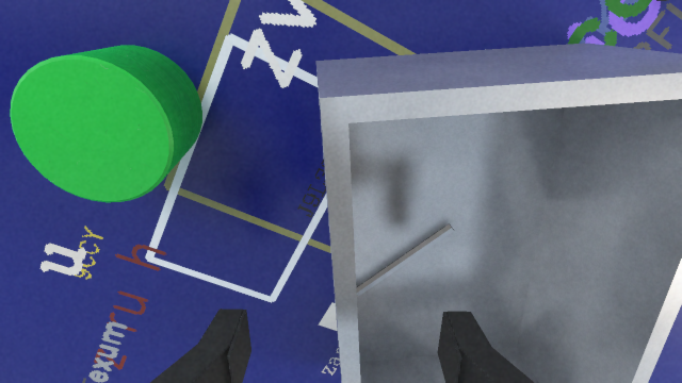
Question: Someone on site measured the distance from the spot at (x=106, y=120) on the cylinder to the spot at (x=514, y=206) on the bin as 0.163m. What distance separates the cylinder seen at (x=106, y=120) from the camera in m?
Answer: 0.112

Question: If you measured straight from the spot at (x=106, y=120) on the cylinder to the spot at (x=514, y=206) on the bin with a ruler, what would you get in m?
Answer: 0.163

